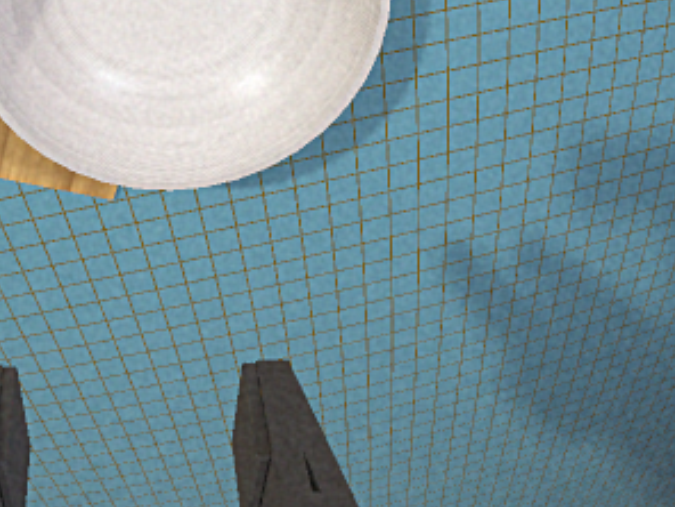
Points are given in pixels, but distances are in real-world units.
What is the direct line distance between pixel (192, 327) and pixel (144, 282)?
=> Approx. 0.039 m
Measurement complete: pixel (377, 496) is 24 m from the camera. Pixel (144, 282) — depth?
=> Approx. 0.337 m
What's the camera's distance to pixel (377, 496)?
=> 24 m can't be right. It looks like about 0.524 m.
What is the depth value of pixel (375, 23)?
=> Approx. 0.241 m
